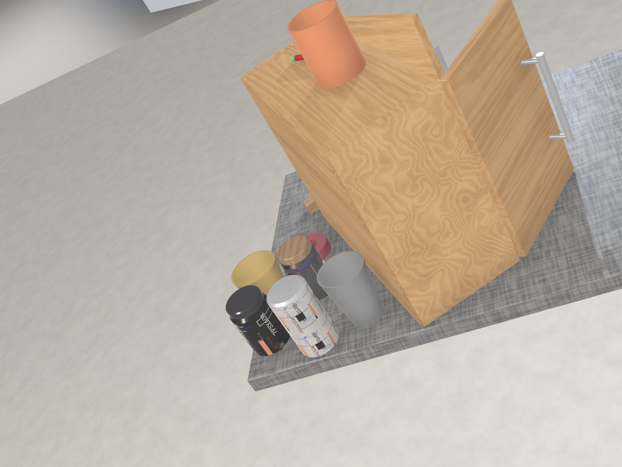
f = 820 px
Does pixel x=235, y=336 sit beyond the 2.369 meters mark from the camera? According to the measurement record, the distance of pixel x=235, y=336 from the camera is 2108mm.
no
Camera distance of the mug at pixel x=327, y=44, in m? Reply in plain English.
The depth is 0.849 meters.
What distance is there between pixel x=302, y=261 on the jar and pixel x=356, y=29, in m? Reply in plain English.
Straight line: 0.292 meters.
